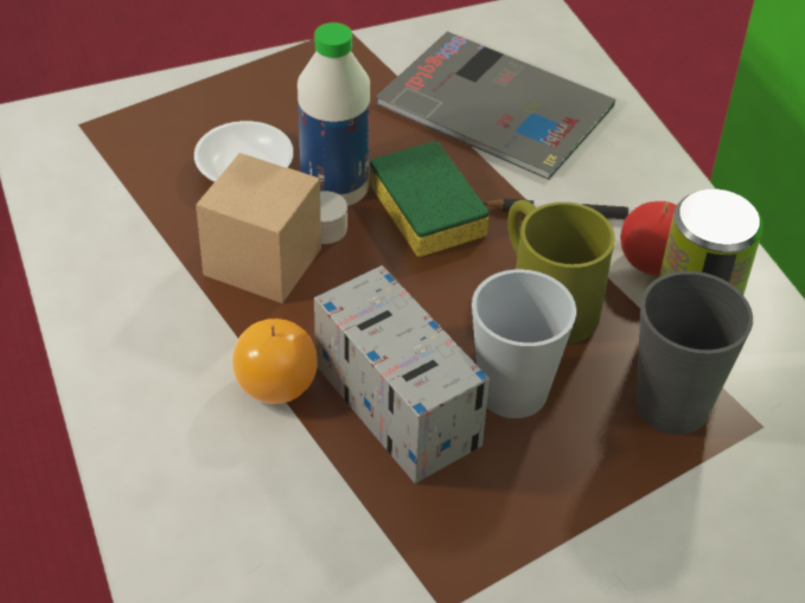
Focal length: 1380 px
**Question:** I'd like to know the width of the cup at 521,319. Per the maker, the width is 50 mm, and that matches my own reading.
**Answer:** 50 mm.

